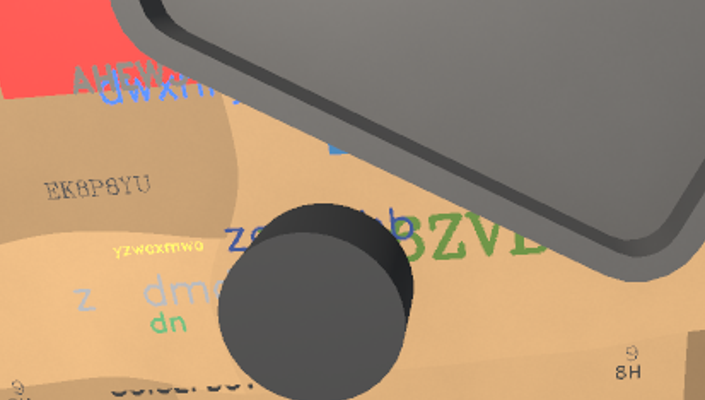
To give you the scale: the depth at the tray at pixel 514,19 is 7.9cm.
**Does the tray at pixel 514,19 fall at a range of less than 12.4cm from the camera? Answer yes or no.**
yes

